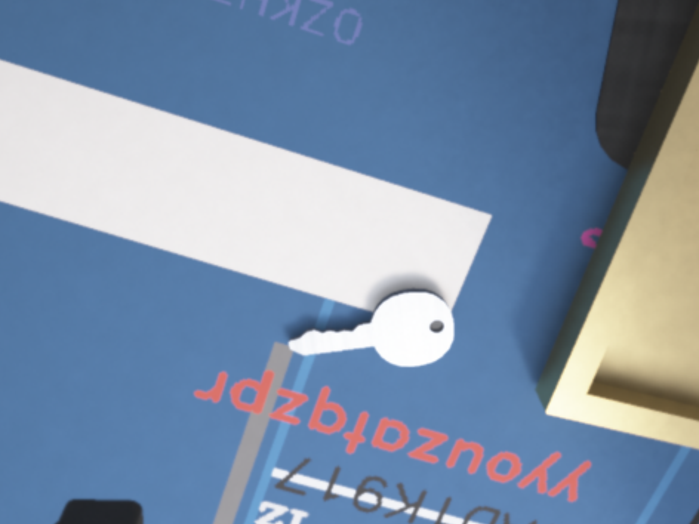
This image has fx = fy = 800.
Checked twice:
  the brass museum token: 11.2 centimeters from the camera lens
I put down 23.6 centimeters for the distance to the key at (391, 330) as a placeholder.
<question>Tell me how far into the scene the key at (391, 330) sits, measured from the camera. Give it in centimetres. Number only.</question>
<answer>20</answer>
